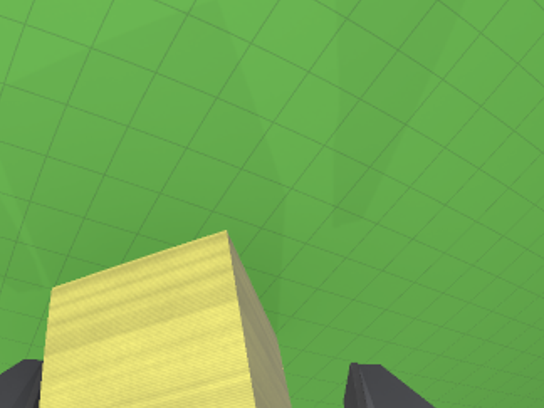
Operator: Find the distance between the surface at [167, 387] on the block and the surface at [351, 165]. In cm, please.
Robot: 5.2
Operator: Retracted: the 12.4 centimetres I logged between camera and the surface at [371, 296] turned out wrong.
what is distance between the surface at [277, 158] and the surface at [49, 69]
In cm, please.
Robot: 4.2
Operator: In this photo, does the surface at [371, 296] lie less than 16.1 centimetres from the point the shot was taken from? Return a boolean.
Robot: True
